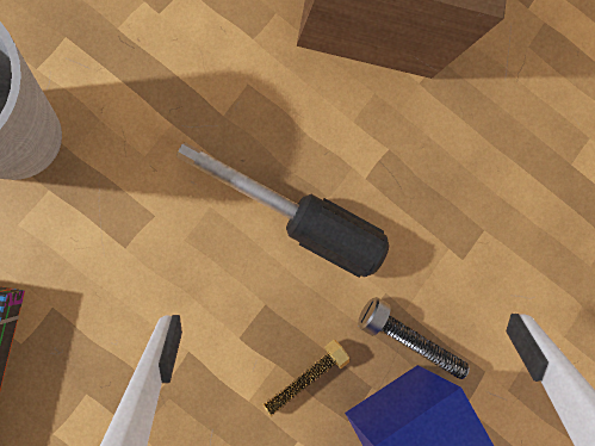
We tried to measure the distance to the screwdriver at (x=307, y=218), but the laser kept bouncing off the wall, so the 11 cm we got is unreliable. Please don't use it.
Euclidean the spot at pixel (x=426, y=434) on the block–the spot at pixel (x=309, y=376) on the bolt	6.2 cm
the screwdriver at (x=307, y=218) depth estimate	24.1 cm
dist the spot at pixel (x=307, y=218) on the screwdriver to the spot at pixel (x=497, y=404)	15.3 cm
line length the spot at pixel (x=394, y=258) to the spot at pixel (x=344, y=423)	9.2 cm
